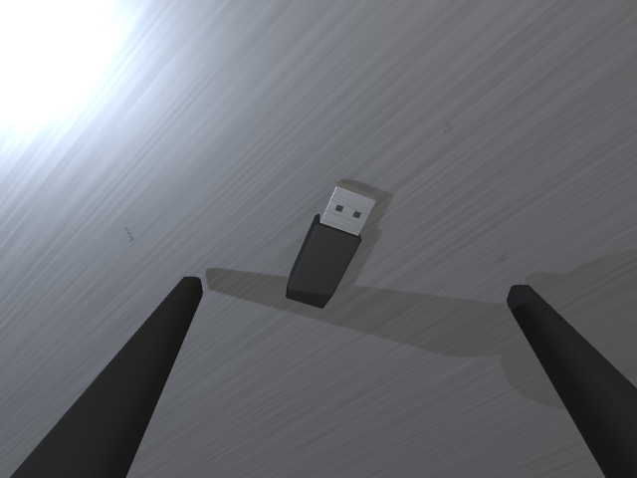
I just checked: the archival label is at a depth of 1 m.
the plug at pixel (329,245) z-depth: 0.11 m
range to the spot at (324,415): 0.16 m
